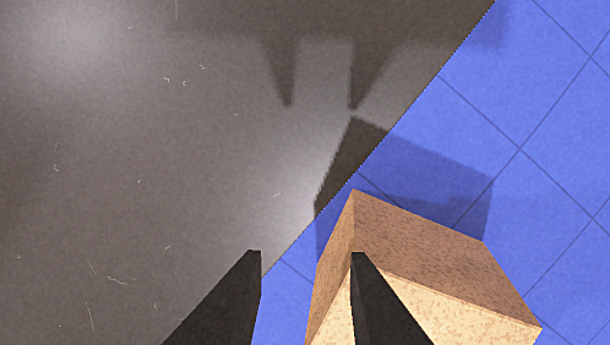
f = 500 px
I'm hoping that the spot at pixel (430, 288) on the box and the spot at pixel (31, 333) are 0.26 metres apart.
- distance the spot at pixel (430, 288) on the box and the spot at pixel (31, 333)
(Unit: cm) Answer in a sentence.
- A straight line from the spot at pixel (430, 288) on the box to the spot at pixel (31, 333) would be 25.2 cm long.
